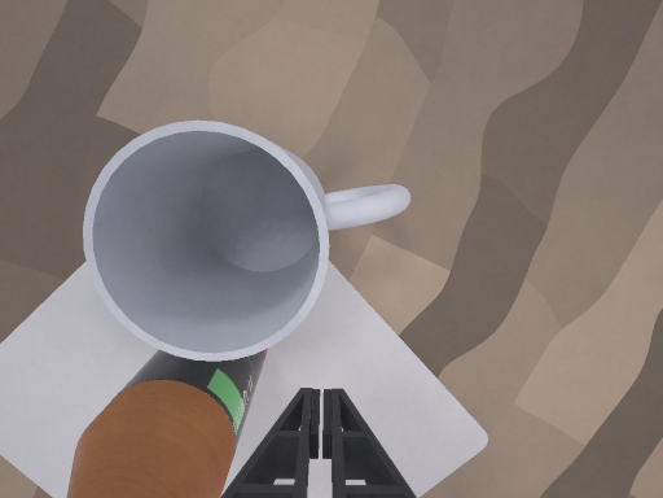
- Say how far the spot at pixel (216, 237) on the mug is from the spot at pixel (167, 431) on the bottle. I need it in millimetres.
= 123
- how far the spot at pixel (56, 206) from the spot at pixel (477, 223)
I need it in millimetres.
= 254
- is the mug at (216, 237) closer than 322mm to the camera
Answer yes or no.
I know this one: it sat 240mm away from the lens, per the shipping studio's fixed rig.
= yes
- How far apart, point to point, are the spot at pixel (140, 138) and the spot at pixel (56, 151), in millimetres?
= 155
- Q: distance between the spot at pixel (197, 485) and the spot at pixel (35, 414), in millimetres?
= 202
